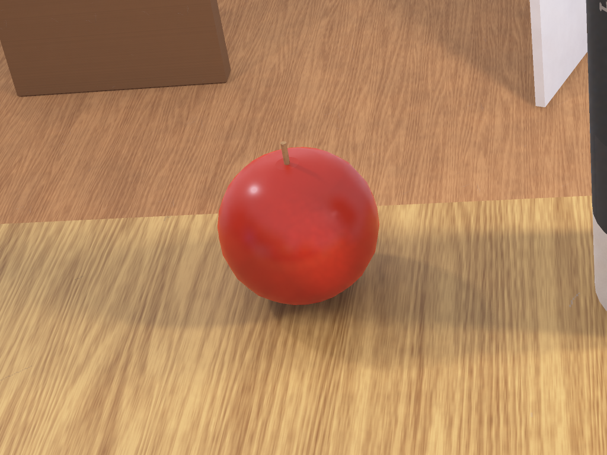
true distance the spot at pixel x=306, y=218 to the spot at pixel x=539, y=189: 119 cm
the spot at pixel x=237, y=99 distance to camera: 201 cm
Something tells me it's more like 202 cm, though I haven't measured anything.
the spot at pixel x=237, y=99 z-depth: 201 cm
